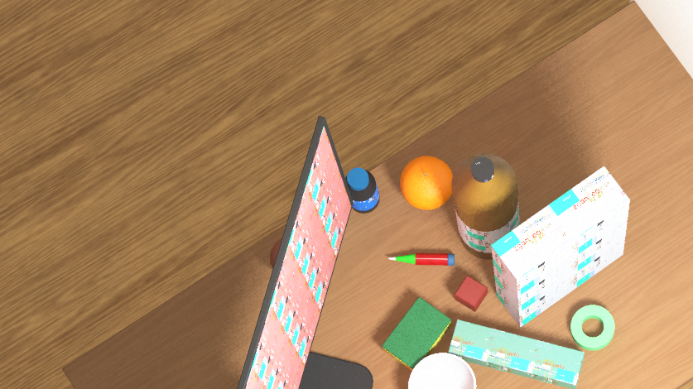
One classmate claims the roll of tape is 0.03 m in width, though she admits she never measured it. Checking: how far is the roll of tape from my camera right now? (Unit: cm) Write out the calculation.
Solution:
Actual size ≈ 6.1 cm
Edge pixels: (571, 323), (614, 332)
Size in the image = √((614 - 571)² + (332 - 323)²) = 44 px
Focal length ≈ 2120 px
Depth = focal length · actual size / size in the image = 2120 · 6.1 / 44 = 293.9 cm
